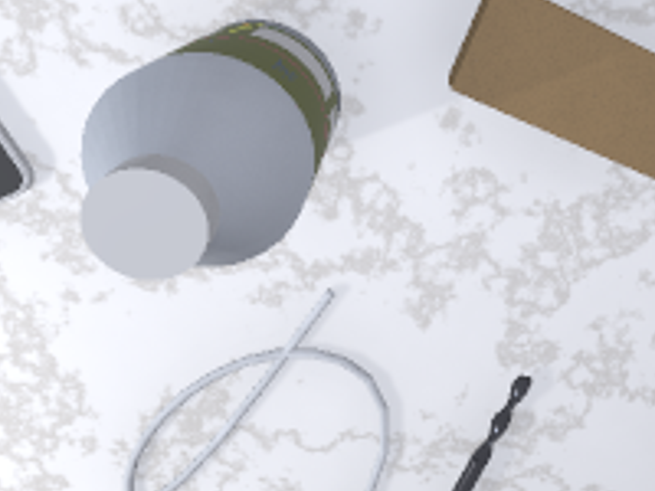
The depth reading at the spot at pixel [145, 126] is 23 cm.
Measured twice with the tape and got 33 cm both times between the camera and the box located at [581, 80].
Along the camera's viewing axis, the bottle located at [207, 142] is 24 cm out.
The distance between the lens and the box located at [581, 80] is 33 cm.
